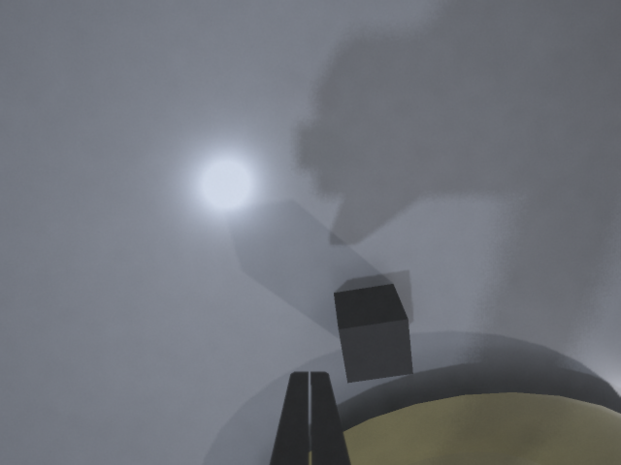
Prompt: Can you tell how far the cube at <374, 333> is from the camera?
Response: 15.6 cm.

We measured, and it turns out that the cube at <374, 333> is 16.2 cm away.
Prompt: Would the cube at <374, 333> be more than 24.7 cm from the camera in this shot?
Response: No.

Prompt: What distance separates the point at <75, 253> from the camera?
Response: 17.8 cm.

